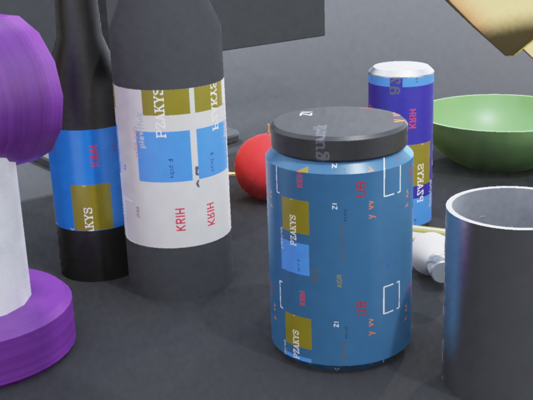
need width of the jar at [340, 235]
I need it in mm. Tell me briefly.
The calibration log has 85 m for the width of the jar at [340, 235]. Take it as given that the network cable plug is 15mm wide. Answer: It looks closer to 85mm, so I'd double-check that 85 m.
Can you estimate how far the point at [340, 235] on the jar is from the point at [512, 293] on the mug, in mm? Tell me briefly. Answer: roughly 100mm
